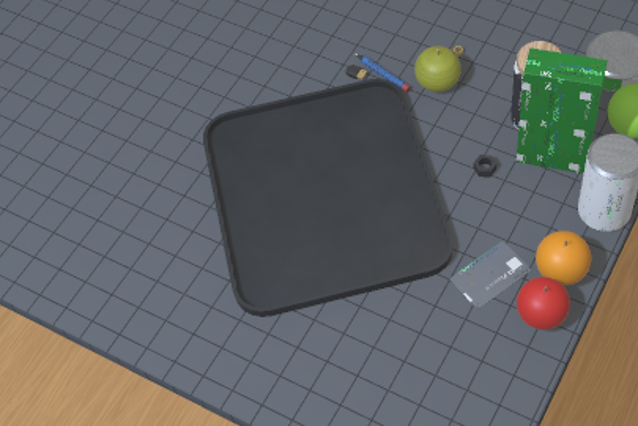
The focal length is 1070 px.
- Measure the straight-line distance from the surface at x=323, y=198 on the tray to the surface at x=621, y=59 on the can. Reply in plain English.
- I get 0.44 meters.
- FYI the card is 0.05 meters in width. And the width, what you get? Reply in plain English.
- 0.05 meters wide.
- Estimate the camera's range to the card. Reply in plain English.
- 1.32 meters from the camera.
